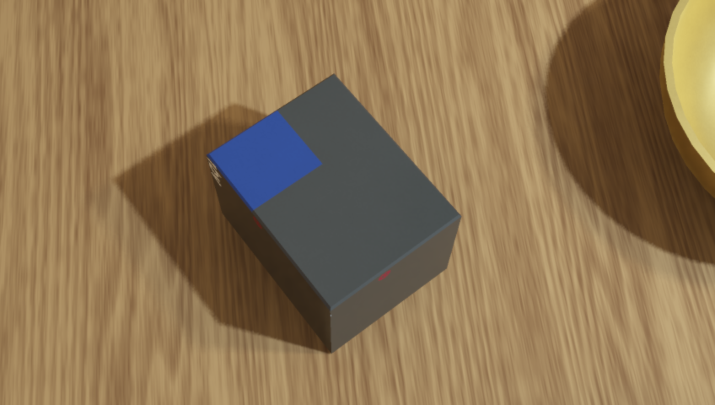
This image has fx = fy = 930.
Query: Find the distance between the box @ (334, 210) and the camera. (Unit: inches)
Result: 11.9
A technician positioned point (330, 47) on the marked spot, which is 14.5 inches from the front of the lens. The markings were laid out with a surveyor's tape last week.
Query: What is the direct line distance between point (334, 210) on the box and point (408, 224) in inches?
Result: 0.9
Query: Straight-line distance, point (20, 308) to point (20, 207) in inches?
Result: 1.5
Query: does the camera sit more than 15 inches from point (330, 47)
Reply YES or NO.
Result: NO.
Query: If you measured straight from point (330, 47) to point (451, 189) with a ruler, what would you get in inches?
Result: 3
